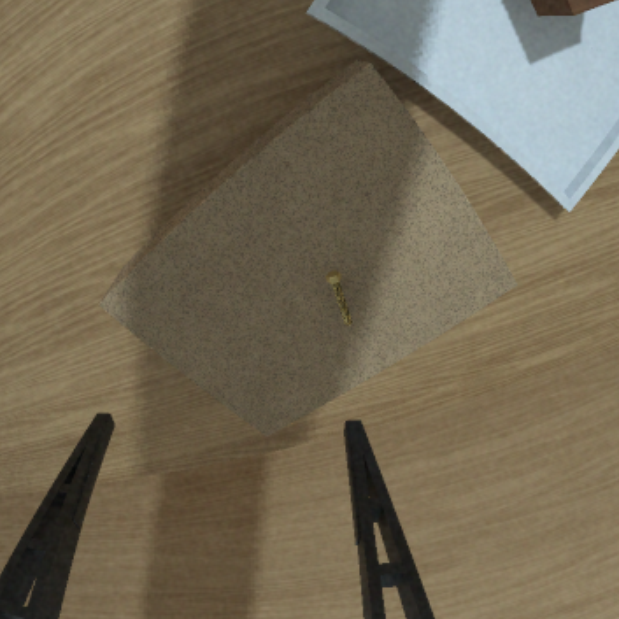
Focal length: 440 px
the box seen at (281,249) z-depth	20.1 cm
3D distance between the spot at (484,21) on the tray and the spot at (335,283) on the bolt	15.5 cm
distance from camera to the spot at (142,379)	30.6 cm
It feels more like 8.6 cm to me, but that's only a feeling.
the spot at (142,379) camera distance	30.6 cm
